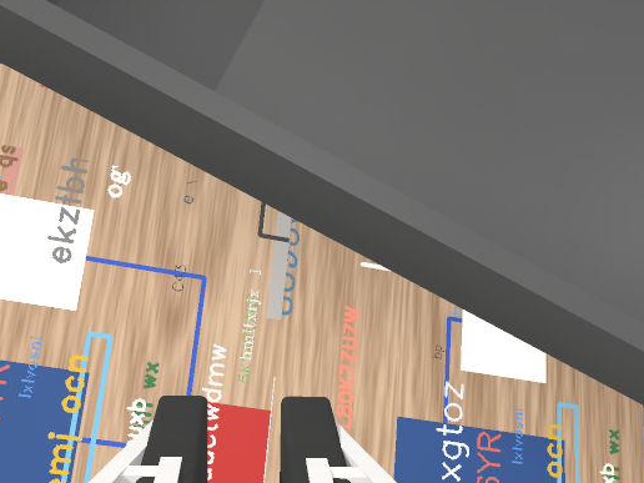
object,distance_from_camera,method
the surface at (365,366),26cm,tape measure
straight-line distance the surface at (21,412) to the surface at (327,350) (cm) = 9.3
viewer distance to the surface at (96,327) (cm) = 23.8
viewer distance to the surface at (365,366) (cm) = 26
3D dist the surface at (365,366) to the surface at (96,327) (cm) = 8.4
